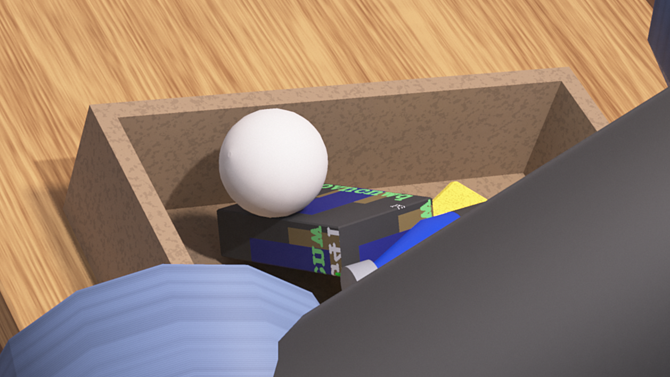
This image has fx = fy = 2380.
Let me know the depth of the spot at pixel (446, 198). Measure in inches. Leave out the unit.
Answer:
51.8
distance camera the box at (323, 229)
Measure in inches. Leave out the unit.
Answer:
48.1
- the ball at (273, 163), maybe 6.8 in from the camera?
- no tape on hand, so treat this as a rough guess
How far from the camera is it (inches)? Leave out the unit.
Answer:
47.9
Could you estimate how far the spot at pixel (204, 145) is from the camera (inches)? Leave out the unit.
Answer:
50.6
